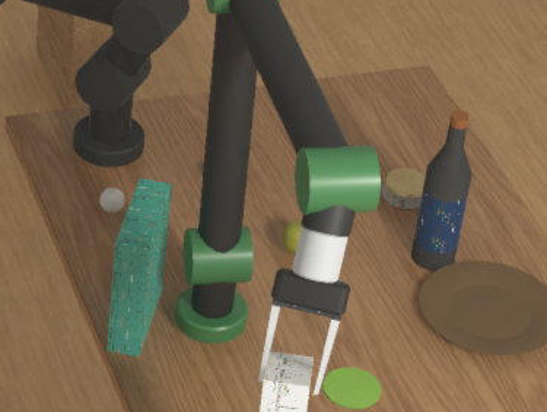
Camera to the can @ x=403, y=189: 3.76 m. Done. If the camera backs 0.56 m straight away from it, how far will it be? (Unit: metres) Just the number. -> 4.32
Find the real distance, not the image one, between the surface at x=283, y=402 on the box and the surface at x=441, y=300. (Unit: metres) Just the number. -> 0.79
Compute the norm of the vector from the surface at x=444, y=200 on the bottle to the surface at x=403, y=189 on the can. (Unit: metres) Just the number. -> 0.22
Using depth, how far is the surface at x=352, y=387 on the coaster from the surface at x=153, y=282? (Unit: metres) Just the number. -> 0.36
